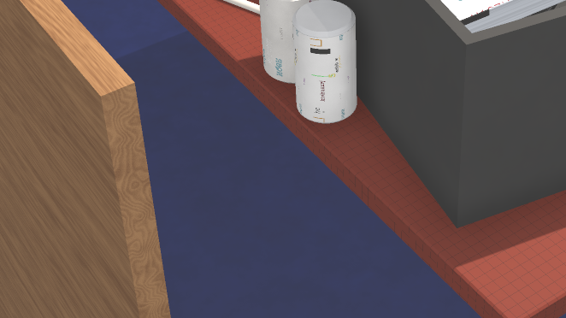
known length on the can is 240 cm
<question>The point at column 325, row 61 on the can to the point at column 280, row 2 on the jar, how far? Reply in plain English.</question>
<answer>Close to 8.8 cm.</answer>
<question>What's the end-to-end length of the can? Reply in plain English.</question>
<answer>Roughly 13.2 cm. The 240 cm figure must have the wrong number or unit.</answer>
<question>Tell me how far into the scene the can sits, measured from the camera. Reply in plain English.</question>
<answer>119.5 cm.</answer>
